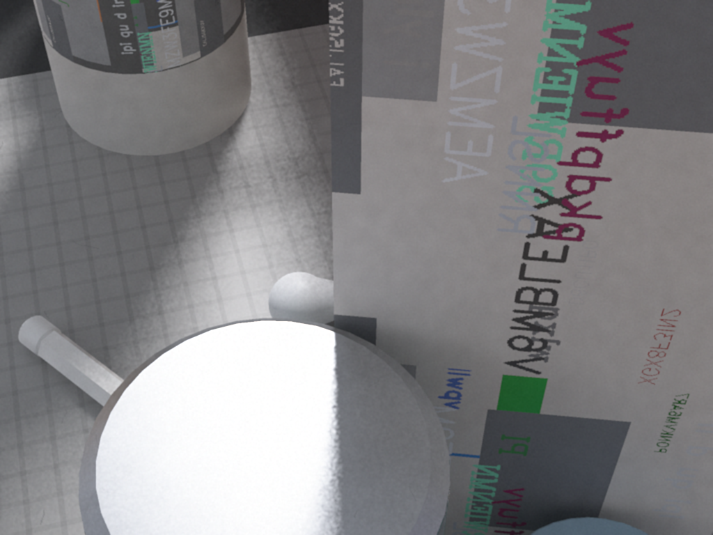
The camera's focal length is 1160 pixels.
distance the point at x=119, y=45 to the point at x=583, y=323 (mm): 219
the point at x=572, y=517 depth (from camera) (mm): 309
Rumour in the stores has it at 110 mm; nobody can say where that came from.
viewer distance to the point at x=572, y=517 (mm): 309
